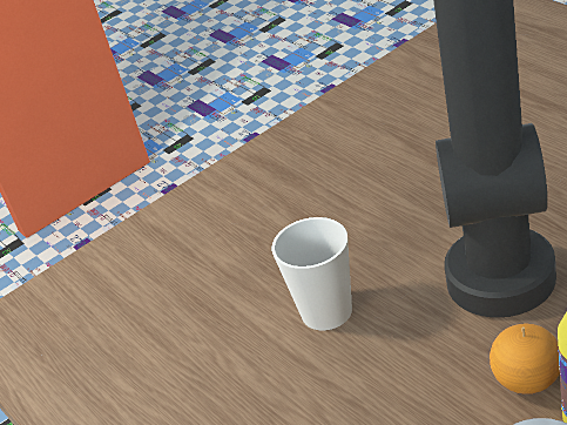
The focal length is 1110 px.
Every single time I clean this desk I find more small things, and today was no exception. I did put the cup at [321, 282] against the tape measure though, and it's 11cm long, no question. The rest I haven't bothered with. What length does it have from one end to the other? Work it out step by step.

Physical span ≈ 11.0 cm (as stated)
No estimate is needed, so the answer is 11.0 cm.
